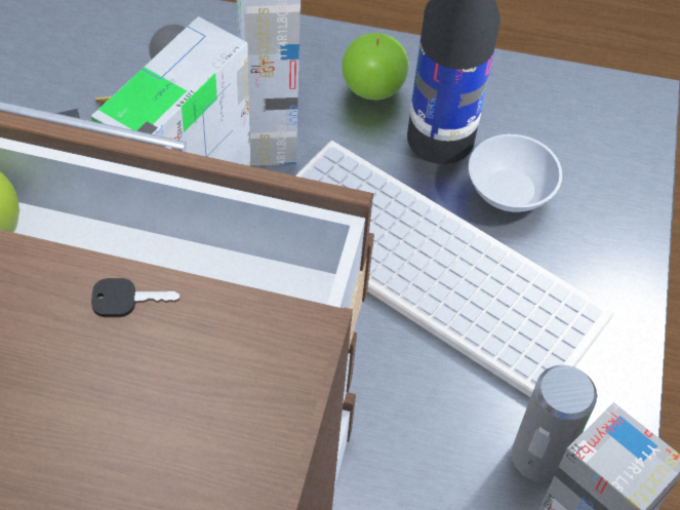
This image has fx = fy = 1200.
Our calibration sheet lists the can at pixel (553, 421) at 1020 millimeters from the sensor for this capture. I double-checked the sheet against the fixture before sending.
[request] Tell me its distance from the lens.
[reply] 1020 millimeters
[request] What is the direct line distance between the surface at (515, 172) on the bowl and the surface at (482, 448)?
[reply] 335 millimeters
